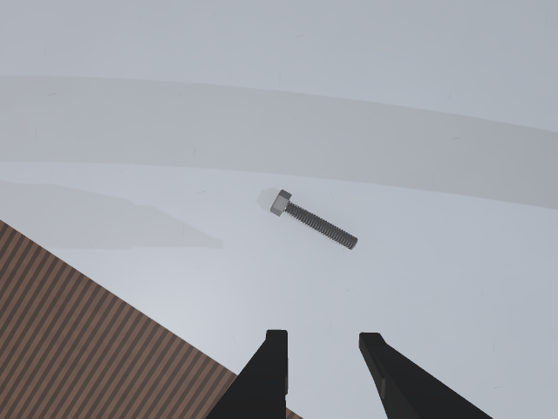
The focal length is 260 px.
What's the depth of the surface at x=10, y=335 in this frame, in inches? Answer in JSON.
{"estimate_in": 39.5}
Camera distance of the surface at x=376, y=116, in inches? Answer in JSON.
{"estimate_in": 8.8}
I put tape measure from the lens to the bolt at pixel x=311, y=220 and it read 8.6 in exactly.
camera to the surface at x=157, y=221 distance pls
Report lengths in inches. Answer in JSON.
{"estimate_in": 9.3}
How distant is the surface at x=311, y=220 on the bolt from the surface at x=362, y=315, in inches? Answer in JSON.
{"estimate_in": 3.9}
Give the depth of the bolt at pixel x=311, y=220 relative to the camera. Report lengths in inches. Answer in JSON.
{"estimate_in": 8.6}
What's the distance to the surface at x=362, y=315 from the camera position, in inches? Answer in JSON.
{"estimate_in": 9.2}
